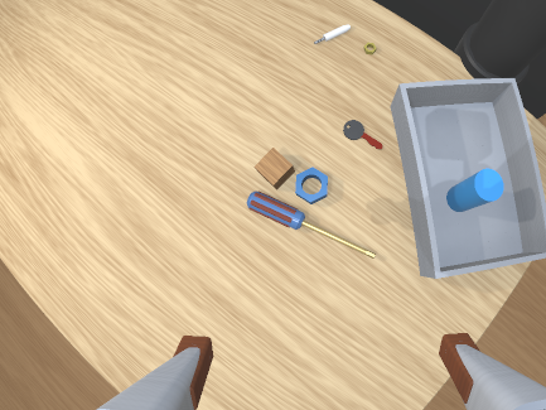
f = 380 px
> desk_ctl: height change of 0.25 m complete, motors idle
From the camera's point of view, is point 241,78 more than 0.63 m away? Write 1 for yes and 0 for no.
0
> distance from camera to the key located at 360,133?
0.4 m
